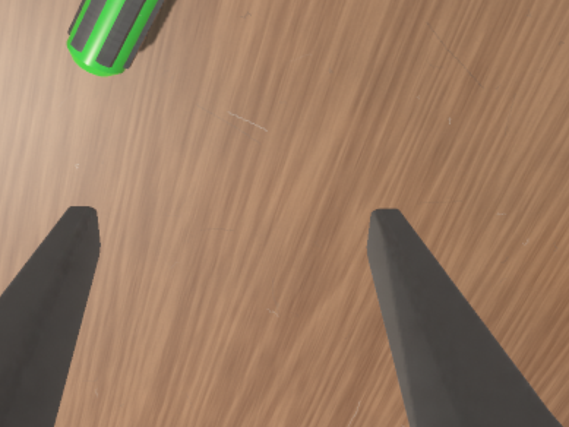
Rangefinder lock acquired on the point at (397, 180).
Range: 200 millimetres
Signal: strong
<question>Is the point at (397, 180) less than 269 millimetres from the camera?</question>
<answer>yes</answer>
